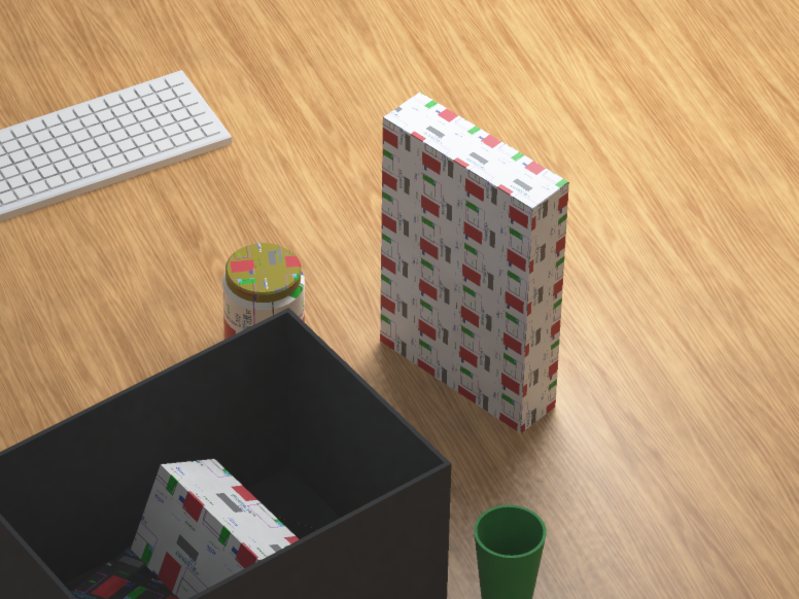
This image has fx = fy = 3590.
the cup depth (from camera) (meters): 3.41
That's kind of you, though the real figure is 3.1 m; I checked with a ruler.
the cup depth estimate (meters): 3.1
